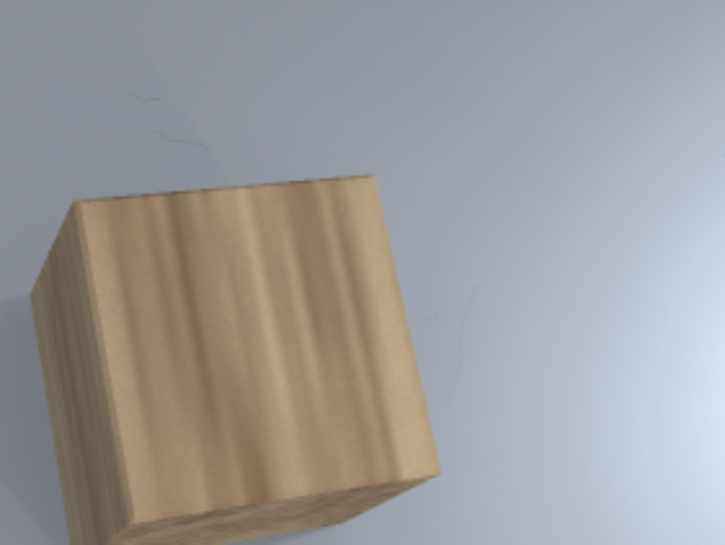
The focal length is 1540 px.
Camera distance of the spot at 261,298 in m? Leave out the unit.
0.246

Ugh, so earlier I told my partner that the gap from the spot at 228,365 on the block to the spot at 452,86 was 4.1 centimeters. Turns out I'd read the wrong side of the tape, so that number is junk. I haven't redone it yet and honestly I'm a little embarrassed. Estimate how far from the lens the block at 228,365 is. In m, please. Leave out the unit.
0.241

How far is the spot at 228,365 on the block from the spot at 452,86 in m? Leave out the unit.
0.115

